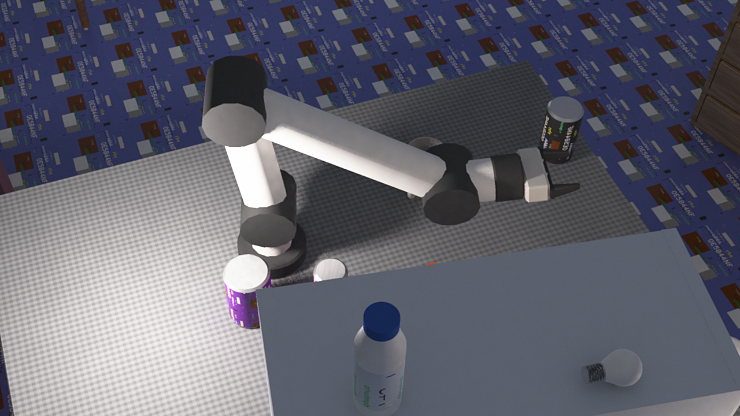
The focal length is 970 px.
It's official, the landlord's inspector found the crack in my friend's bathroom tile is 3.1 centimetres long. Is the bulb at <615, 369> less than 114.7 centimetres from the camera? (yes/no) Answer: Yes.
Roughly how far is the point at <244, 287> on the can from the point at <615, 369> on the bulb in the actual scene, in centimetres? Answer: 75.5 centimetres.
